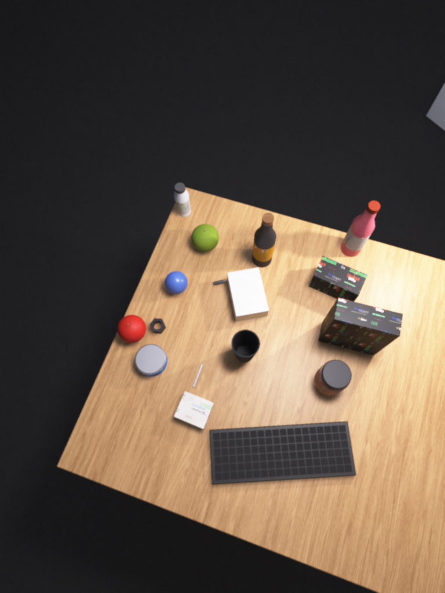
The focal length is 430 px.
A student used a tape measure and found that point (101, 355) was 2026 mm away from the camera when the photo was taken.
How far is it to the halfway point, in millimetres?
1013
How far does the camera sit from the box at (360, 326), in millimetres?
1015
